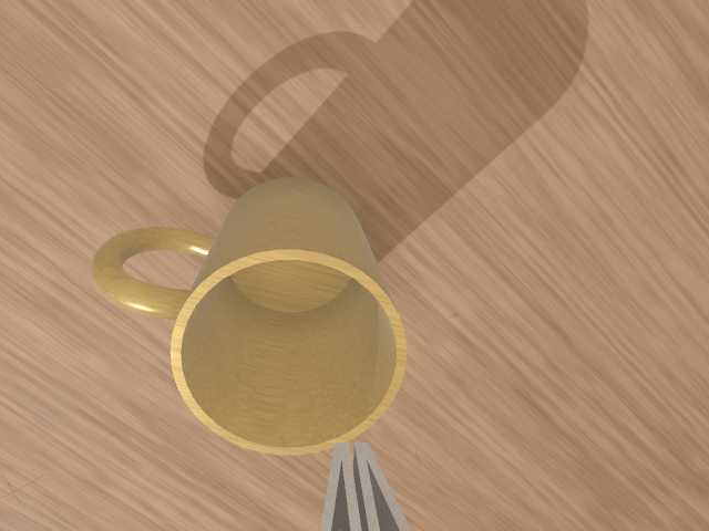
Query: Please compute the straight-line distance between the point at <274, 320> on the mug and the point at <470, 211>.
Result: 10.5 centimetres.
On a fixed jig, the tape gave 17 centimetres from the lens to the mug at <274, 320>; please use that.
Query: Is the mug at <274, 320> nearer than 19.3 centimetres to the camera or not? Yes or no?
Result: Yes.
